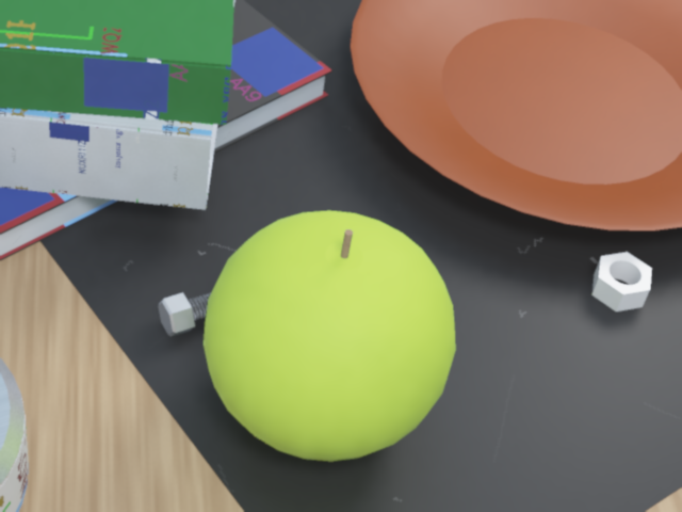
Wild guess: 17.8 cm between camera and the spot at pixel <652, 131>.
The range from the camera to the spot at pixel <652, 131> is 57.4 cm.
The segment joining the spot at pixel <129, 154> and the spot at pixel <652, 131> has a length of 22.9 cm.
